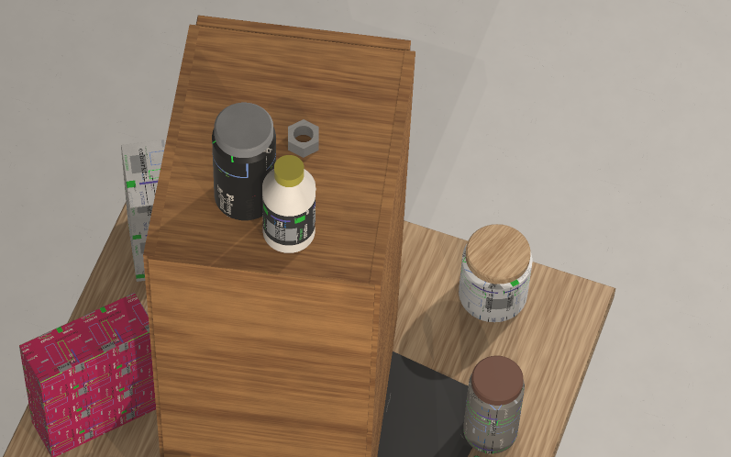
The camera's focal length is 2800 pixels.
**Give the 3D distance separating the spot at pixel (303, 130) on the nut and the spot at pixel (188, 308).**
Approximately 22 cm.

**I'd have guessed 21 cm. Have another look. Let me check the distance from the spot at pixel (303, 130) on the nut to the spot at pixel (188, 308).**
Approximately 22 cm.

